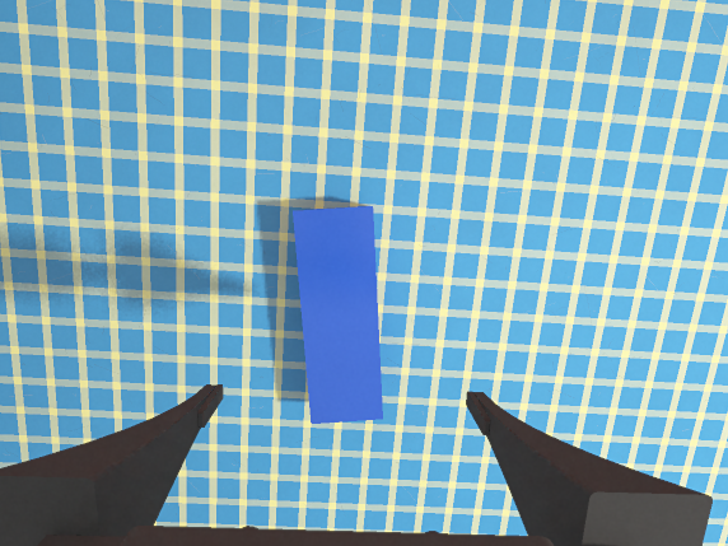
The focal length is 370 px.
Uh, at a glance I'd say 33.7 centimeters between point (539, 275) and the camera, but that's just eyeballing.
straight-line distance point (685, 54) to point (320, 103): 22.7 centimeters.
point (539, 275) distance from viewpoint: 25.8 centimeters.
